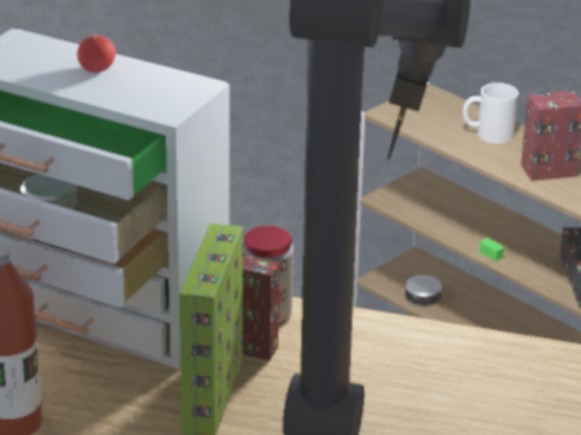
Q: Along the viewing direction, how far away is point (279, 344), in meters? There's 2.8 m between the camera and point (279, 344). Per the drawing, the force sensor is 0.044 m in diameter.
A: 2.8 m
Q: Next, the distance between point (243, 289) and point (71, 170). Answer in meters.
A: about 0.4 m
